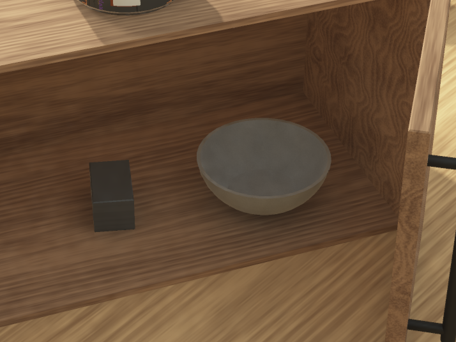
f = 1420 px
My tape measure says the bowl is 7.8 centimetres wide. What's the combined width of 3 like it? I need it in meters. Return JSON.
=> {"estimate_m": 0.234}
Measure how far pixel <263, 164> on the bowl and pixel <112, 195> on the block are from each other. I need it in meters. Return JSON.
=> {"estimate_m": 0.107}
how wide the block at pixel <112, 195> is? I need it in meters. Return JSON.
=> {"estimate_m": 0.024}
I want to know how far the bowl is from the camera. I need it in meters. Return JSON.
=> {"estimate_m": 0.879}
